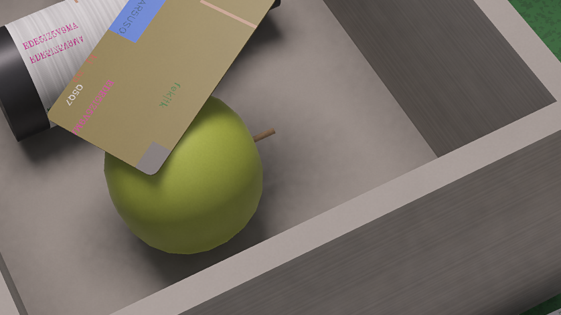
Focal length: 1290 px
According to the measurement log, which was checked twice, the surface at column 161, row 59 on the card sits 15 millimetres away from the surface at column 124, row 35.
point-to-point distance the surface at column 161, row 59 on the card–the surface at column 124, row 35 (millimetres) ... 15
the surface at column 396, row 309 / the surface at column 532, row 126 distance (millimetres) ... 63
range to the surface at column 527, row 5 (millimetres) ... 446
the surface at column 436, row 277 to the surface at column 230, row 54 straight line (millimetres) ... 88
